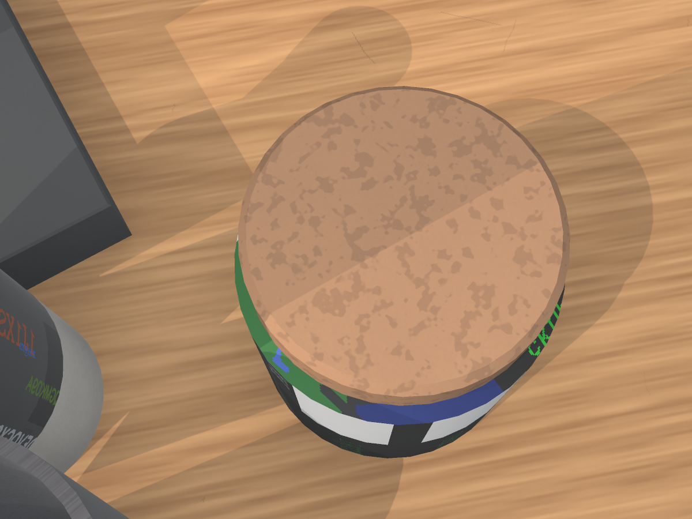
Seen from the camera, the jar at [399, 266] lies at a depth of 183 mm.
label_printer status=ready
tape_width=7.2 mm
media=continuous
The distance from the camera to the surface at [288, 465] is 263 mm.
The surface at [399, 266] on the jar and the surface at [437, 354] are 21 mm apart.
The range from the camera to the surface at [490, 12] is 317 mm.
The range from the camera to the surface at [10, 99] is 275 mm.
